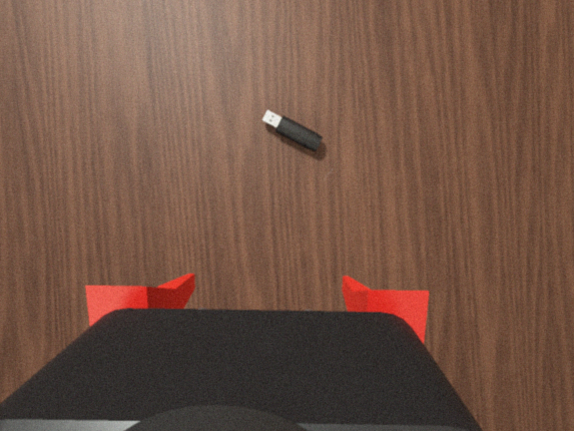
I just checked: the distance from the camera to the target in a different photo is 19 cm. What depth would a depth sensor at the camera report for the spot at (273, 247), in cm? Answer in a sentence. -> In camera coordinates, the spot at (273, 247) has a depth of 23.7 cm.
